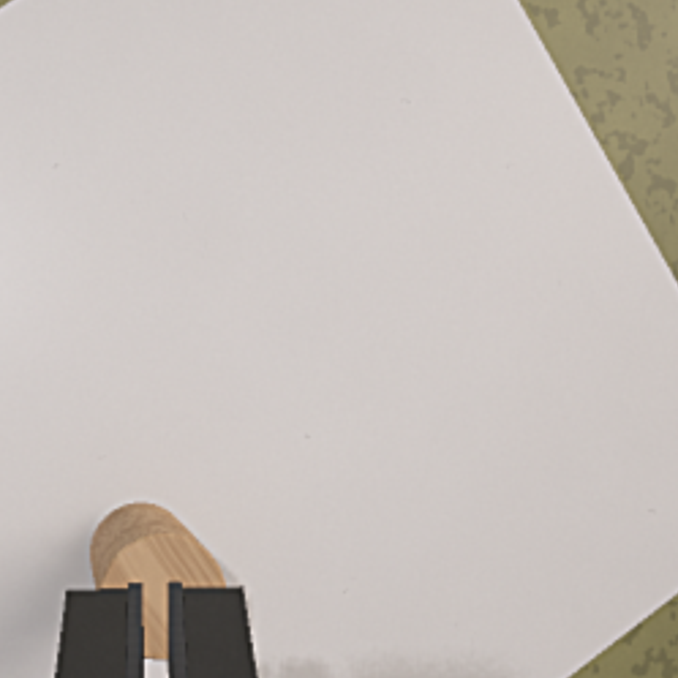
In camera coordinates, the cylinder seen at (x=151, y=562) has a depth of 9 in.
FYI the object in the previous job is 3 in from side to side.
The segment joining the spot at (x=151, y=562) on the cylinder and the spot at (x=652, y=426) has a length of 8.7 in.
